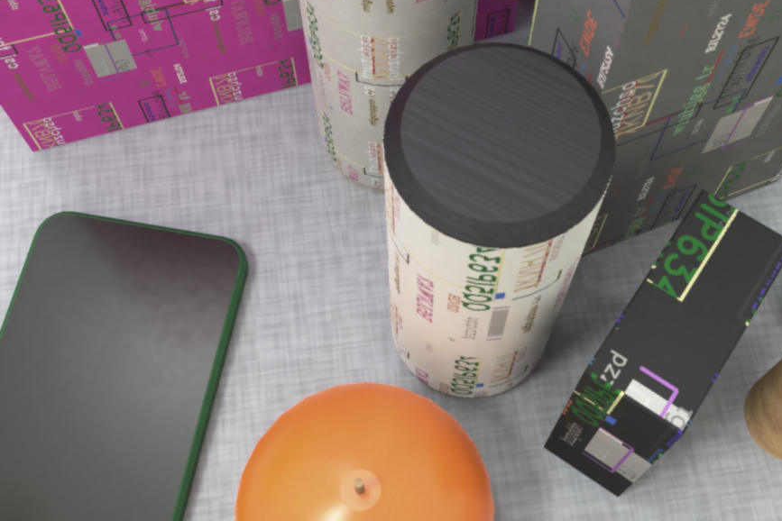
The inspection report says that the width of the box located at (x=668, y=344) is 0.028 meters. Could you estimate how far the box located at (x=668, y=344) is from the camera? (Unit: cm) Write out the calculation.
Physical size ≈ 2.8 cm (given)
Opposite edges: (618, 318), (717, 376)
Size in the image = sqrt((717 - 618)^2 + (376 - 318)^2) = 115 px
Focal length ≈ 1040 px
Distance from the camera = focal length * physical size / size in the image = 1040 * 2.8 / 115 = 25.3 cm
